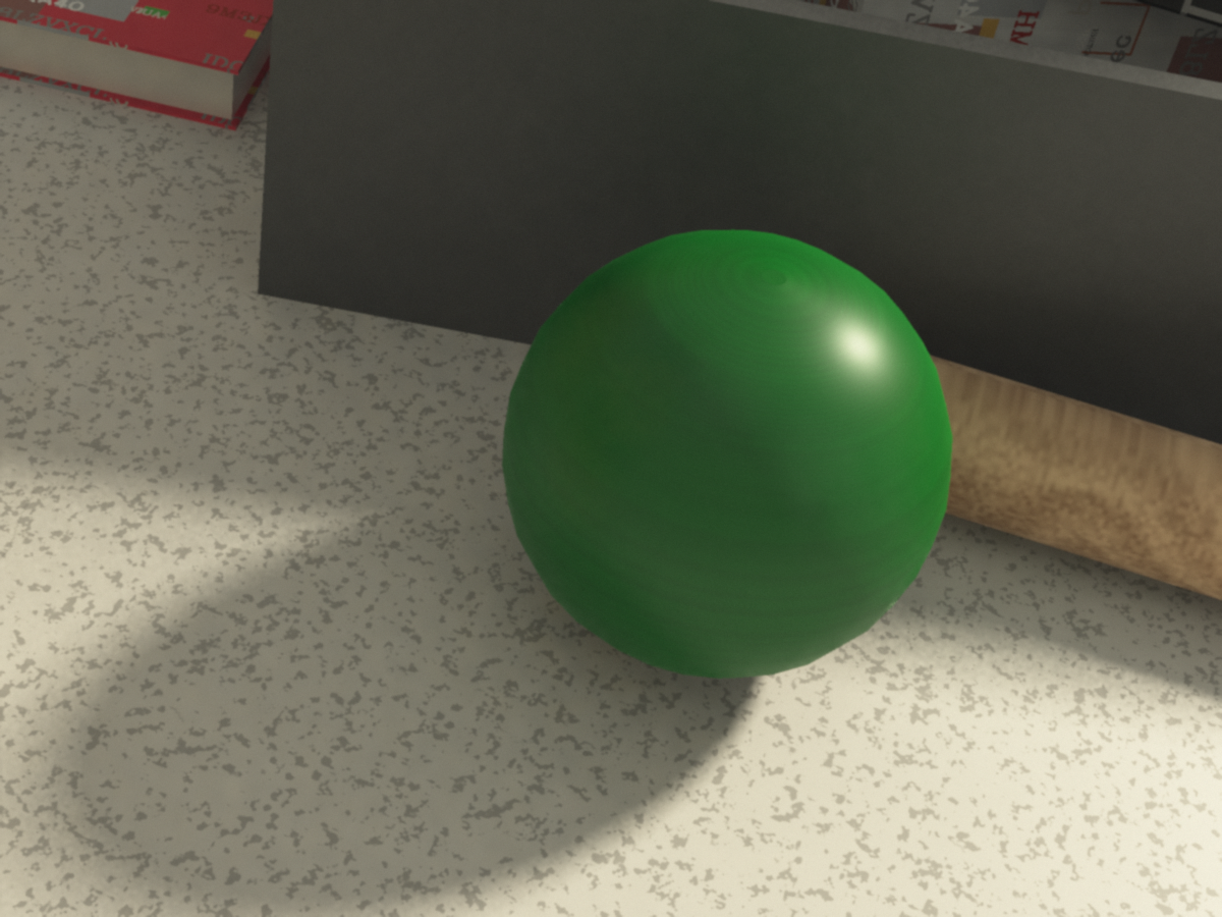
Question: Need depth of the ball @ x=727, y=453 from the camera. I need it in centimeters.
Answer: 26.2

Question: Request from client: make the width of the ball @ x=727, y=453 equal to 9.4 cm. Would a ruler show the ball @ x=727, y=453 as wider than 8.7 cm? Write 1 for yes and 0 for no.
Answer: 0

